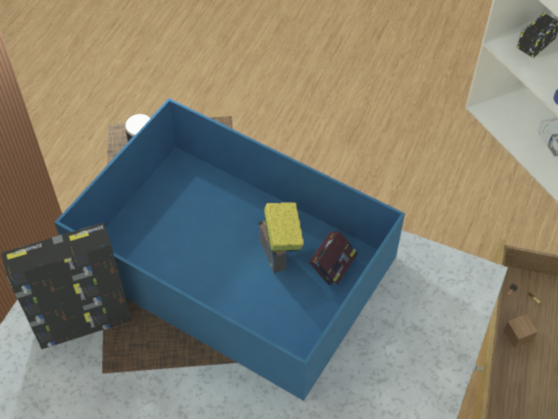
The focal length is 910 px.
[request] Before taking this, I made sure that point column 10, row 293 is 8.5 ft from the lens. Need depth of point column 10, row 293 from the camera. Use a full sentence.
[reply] The camera sees point column 10, row 293 at a depth of 8.5 ft.
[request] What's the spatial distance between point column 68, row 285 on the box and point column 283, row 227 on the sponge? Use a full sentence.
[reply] From point column 68, row 285 on the box to point column 283, row 227 on the sponge it is 1.5 ft.
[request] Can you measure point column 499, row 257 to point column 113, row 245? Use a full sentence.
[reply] The vector from point column 499, row 257 to point column 113, row 245 has a length of 3.2 ft.
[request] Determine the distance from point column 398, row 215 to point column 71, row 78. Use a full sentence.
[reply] In the real scene, point column 398, row 215 and point column 71, row 78 are separated by 5.9 ft, point to point.
